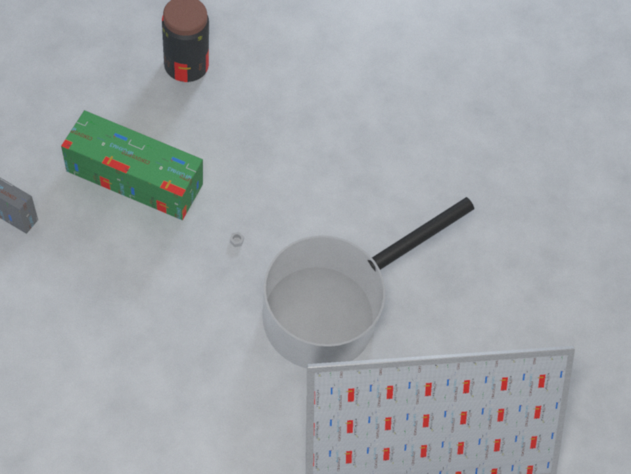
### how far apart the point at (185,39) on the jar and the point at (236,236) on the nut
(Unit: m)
0.31m.

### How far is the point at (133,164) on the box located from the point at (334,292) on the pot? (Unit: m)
0.35m.

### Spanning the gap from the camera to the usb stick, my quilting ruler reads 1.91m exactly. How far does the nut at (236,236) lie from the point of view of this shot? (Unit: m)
1.69m.

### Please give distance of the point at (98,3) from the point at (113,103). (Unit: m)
0.2m.

